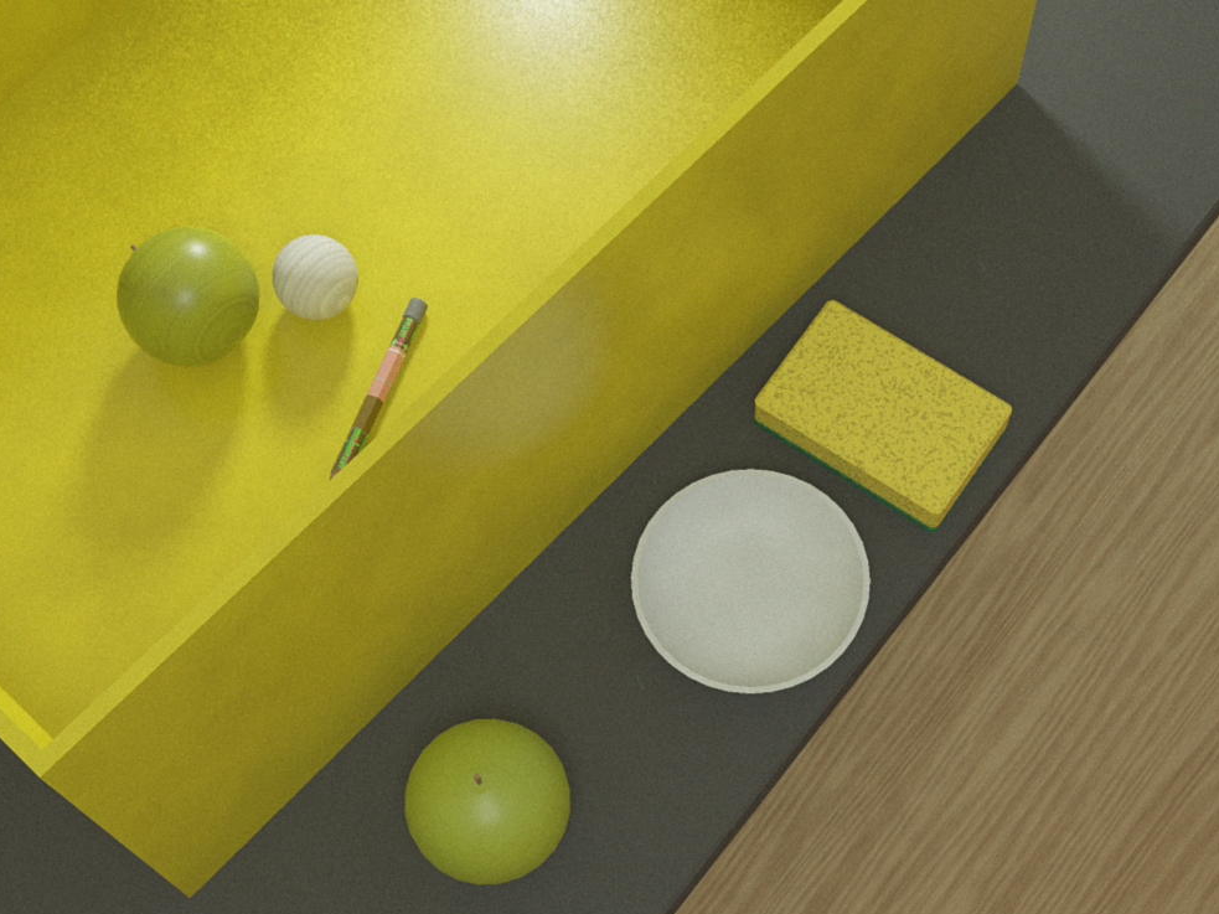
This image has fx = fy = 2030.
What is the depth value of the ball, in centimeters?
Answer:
101 centimeters
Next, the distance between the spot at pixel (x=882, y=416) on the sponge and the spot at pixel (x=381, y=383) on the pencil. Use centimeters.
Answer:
25 centimeters
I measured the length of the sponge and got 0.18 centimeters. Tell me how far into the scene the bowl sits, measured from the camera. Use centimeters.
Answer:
99 centimeters
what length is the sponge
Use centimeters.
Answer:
Roughly 11 centimeters. The 0.18 centimeters figure must have the wrong number or unit.
